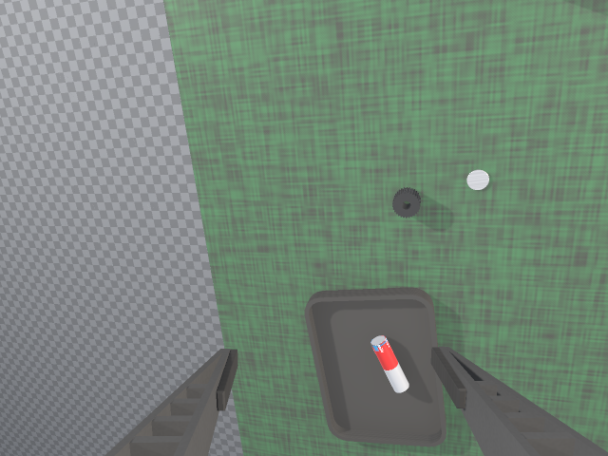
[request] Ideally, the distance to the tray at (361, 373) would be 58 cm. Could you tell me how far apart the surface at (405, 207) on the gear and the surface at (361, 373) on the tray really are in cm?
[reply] They're about 21 cm apart.
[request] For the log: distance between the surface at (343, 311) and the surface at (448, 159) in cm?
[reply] About 20 cm, straight-line.
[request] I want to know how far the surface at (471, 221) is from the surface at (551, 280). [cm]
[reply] Straight line: 9 cm.
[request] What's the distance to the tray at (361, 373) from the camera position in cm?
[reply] The depth is 52 cm.
